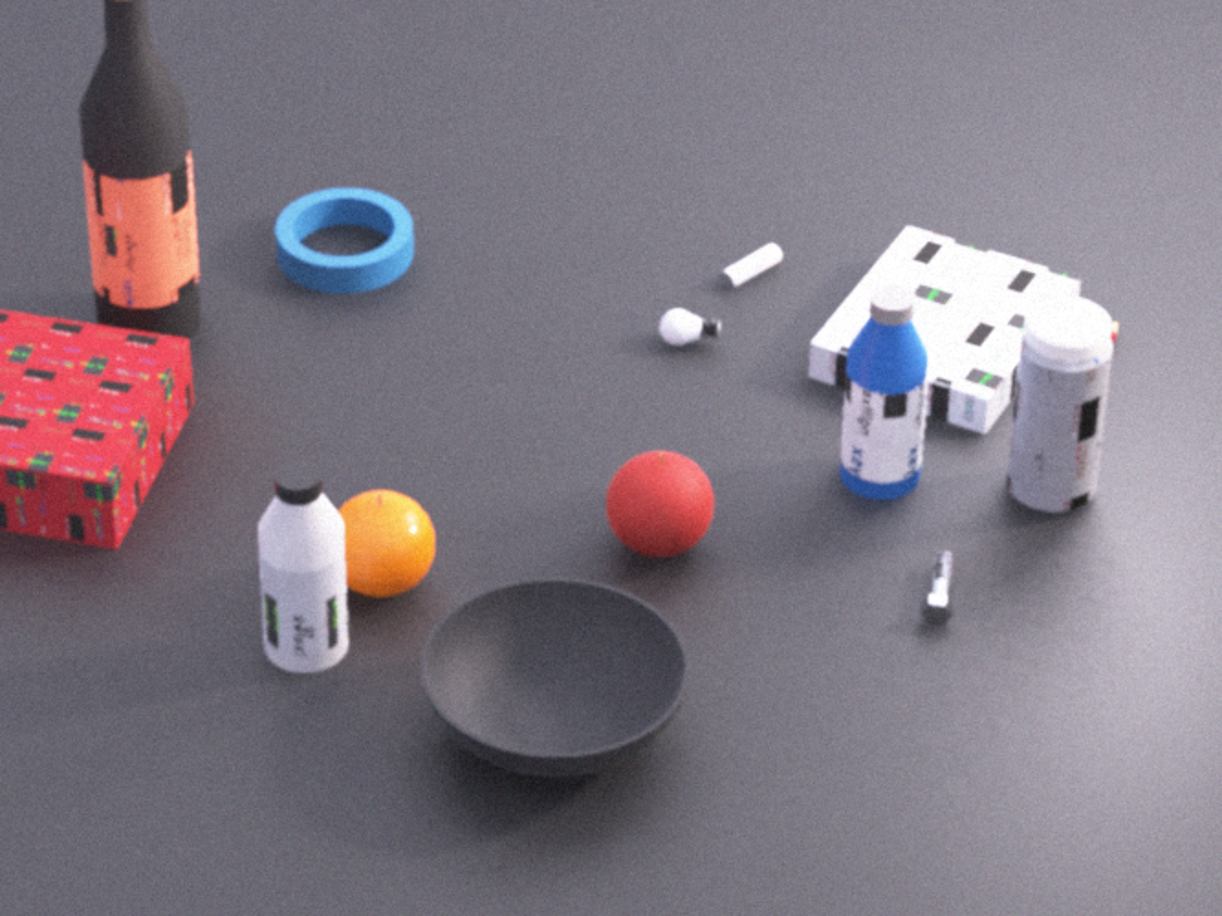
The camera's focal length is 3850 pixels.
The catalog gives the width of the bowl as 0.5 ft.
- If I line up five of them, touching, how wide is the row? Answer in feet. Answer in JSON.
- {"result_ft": 2.5}
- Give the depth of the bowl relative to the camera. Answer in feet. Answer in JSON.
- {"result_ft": 7.4}
